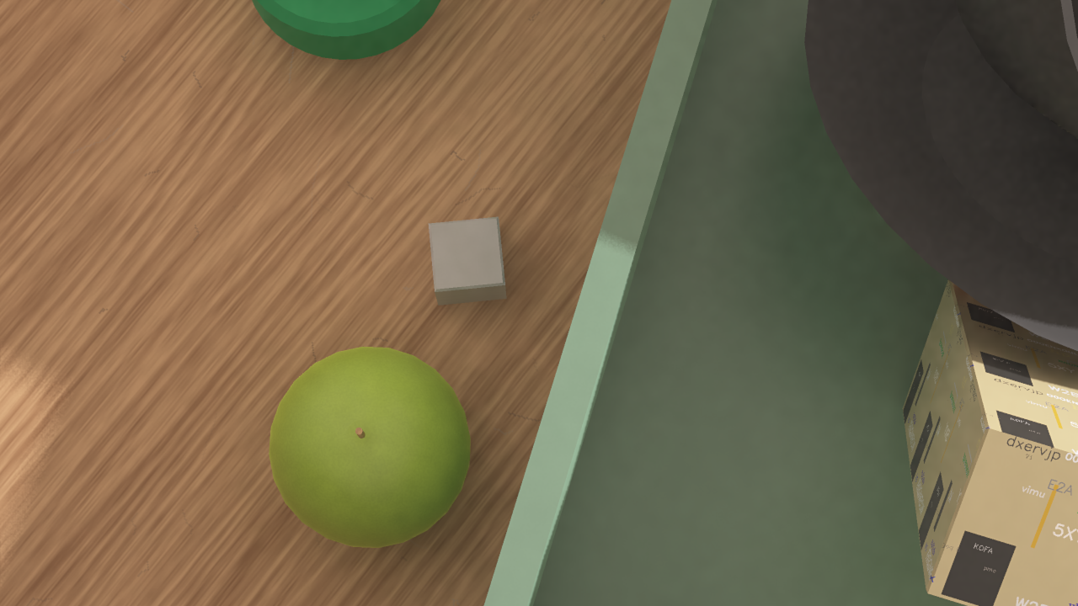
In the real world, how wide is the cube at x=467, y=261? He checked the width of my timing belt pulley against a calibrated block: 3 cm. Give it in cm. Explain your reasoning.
Depth: about 69.1 cm
Opposite edges: (432, 264), (502, 257)
Apparent size = sqrt((502 - 432)^2 + (264 - 257)^2) = 70 px
Focal length: about 1830 px
Real size = depth * apparent size / focal length = 69.1 * 70 / 1830 = 2.6 cm
